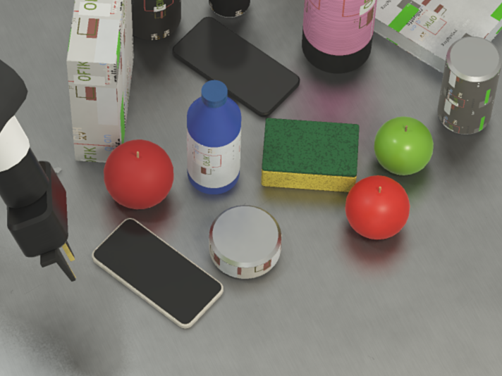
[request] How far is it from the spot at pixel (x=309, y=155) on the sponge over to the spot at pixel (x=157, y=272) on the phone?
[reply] Around 0.23 m.
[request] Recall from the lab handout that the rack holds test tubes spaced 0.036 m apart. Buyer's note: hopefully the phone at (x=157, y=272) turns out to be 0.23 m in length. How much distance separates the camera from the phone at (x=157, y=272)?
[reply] Around 2.52 m.
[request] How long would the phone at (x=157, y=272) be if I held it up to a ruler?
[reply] Around 0.15 m.
